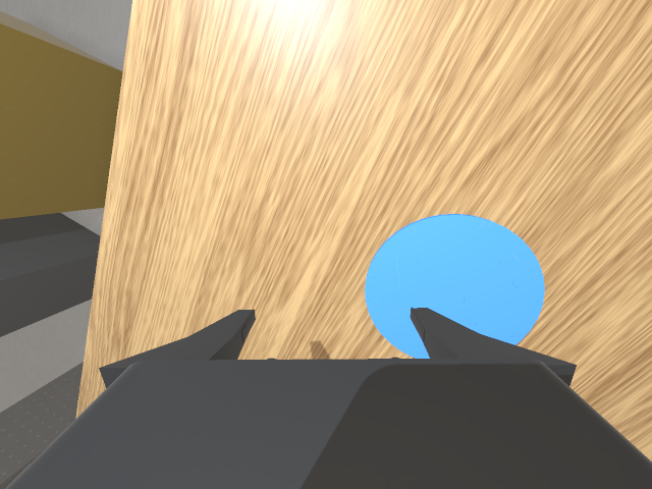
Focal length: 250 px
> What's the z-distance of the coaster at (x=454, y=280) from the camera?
14.8 cm
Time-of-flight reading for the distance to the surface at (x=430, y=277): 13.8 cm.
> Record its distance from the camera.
13.8 cm
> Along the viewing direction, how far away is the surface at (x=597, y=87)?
10.4 cm
